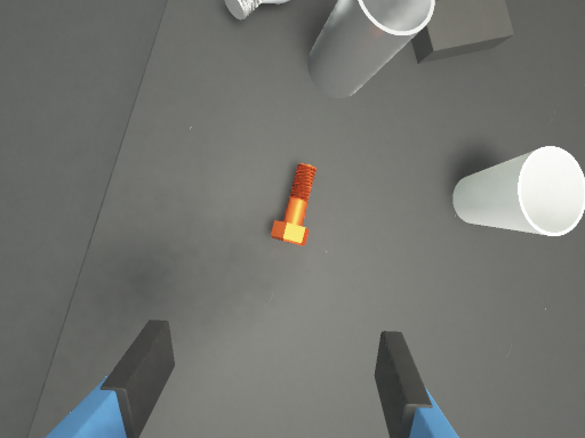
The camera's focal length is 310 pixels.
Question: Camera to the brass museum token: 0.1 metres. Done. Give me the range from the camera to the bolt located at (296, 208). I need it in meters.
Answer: 0.288

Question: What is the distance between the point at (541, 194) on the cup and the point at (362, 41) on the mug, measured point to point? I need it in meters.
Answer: 0.253

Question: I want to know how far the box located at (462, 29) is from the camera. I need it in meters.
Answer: 0.337

